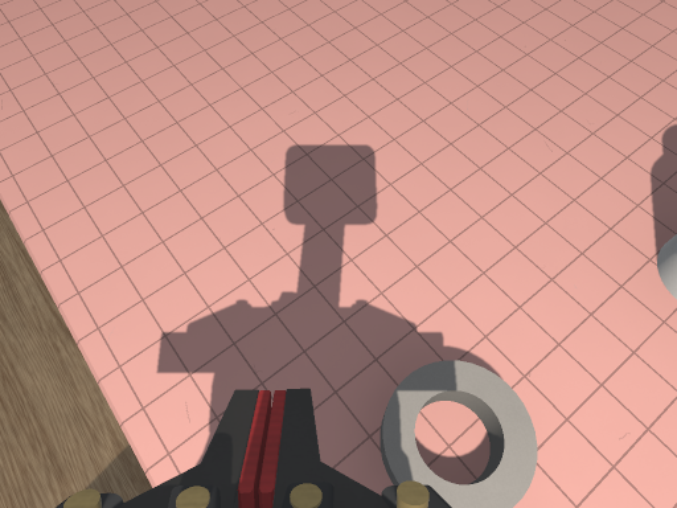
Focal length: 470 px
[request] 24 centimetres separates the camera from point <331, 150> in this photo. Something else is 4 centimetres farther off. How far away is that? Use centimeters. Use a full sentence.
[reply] That comes to 28 centimetres.
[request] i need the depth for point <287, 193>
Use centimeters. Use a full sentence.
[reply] The range from the camera to point <287, 193> is 22.7 centimetres.
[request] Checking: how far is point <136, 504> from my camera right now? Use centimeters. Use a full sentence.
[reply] Relative to the camera, point <136, 504> sits at a depth of 6.3 centimetres.
